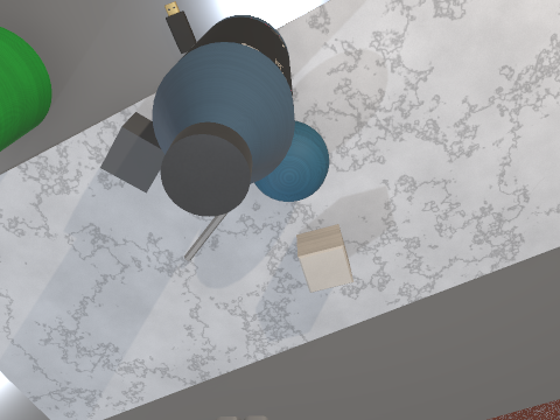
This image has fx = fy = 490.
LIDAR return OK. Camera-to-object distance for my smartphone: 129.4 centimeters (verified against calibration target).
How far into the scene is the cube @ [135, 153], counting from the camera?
Its depth is about 33.1 centimeters.
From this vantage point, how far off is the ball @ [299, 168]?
Estimated at 31.4 centimeters.
